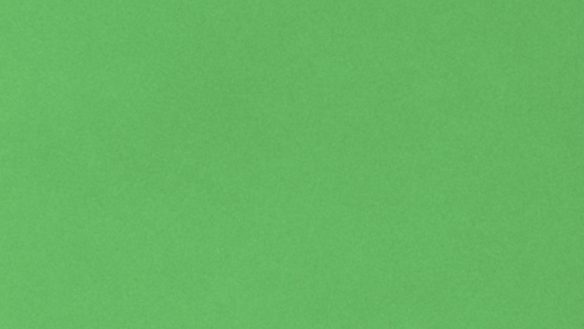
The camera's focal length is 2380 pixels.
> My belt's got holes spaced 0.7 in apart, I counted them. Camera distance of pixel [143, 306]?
14.6 in
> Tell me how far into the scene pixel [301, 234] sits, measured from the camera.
14.8 in
